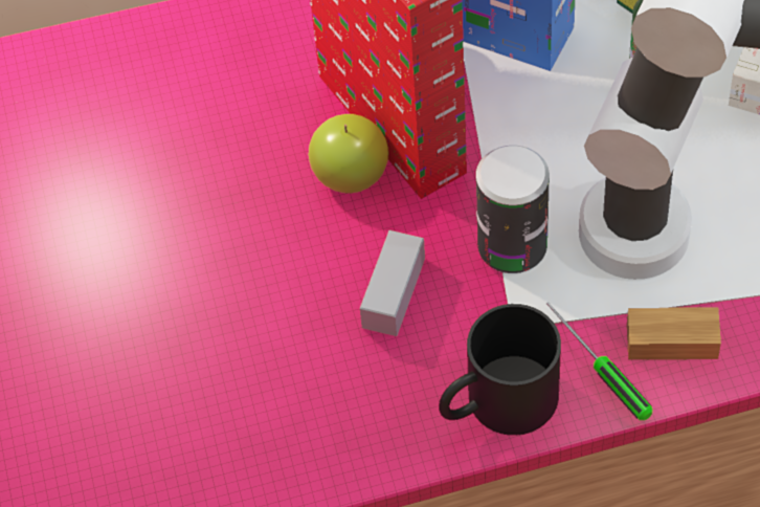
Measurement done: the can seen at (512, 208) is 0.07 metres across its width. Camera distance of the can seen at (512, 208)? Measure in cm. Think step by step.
True size = 7.0 cm, as given
Edges: (477, 210), (548, 210)
Size in pixels = 548 − 477 = 71 px
Focal length ≈ 2050 px
Depth = focal length × true size ÷ size in pixels = 2050 × 7.0 ÷ 71 = 202.1 cm
